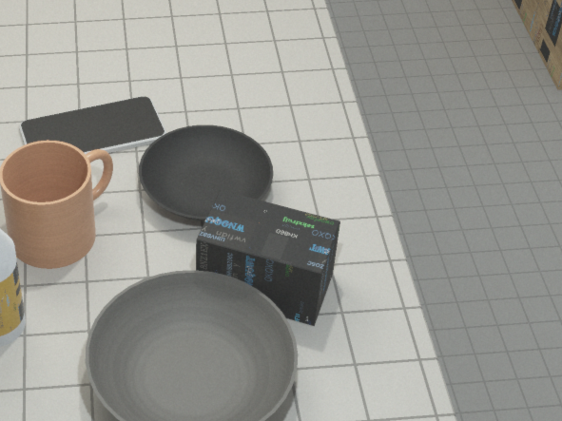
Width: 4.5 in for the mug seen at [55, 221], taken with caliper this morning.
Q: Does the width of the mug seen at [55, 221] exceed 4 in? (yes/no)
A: Yes
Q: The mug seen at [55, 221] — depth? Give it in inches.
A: ~53 in
